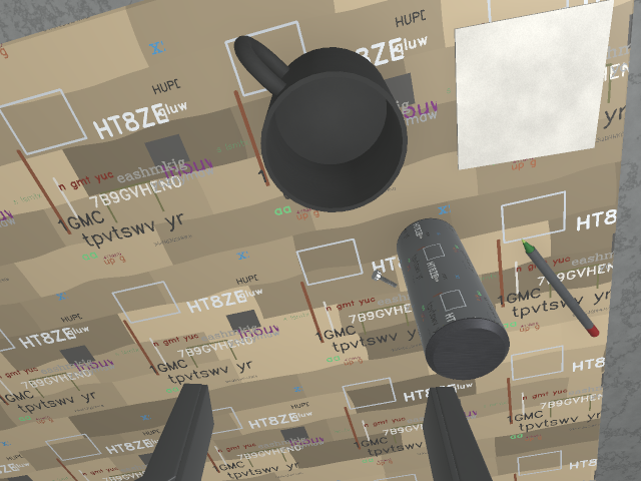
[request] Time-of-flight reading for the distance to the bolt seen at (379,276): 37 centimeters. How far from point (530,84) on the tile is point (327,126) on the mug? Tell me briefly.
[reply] Straight line: 13.2 centimeters.
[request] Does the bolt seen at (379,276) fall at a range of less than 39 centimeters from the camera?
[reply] Yes.
